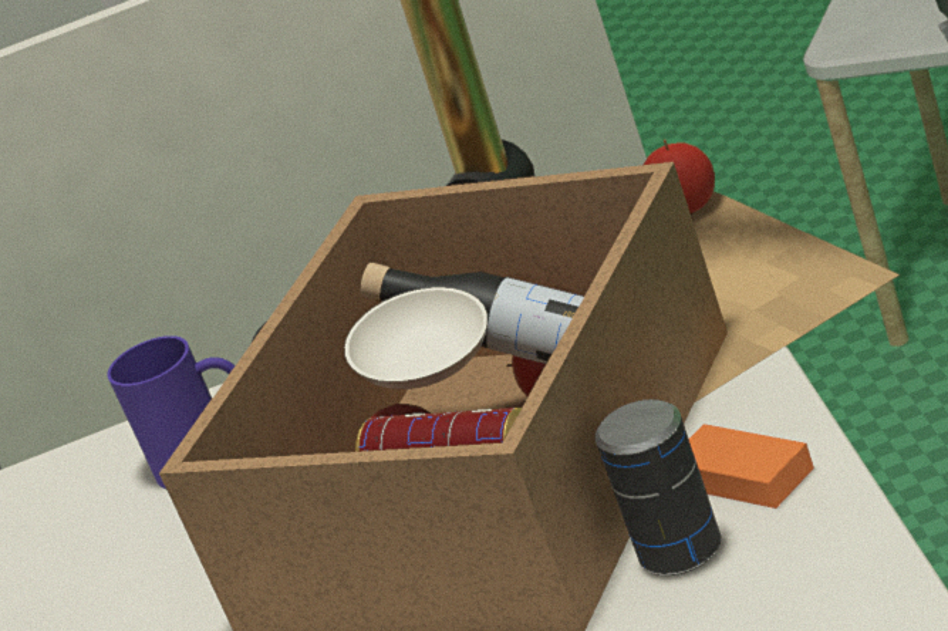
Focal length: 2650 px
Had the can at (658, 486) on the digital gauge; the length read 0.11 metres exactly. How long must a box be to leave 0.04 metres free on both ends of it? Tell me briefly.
Going by the figure you gave, it's 0.19 metres.
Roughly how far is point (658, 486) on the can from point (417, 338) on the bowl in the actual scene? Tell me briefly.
Straight line: 0.25 metres.
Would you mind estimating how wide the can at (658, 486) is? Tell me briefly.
0.05 metres
